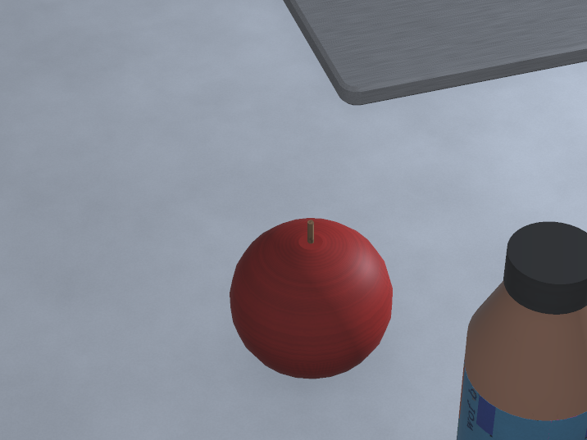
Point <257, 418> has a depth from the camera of 547 mm.
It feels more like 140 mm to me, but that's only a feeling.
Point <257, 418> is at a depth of 547 mm.
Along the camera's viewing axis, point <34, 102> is 718 mm out.
